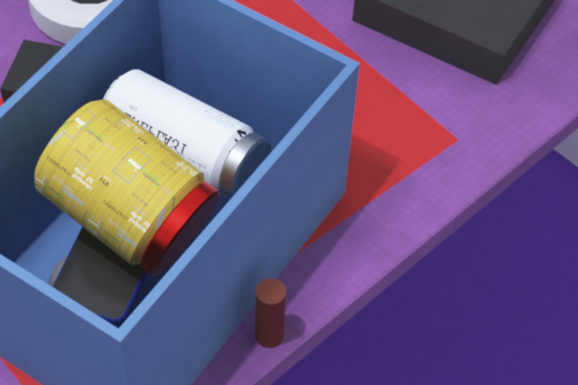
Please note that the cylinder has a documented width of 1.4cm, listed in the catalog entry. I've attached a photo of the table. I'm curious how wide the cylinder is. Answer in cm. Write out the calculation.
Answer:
Real size = 1.4 cm (from the question)
Answer: 1.4 cm
